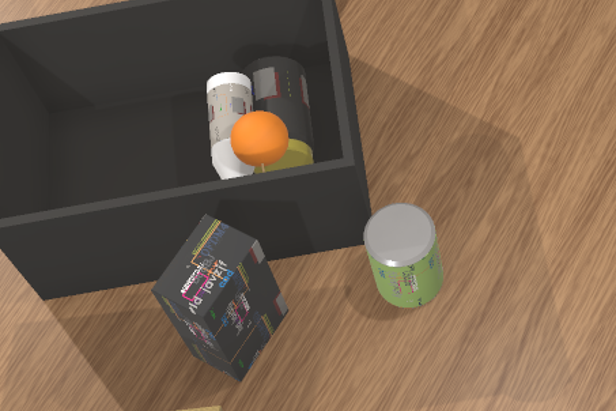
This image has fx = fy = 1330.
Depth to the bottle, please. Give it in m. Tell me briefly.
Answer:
Looks like 1.45 m.
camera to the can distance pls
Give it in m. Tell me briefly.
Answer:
Maybe 1.34 m.
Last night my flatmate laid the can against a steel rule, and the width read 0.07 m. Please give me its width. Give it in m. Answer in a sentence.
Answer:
The answer is 0.07 m.
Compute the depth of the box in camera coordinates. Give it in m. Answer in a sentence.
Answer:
The depth is 1.3 m.
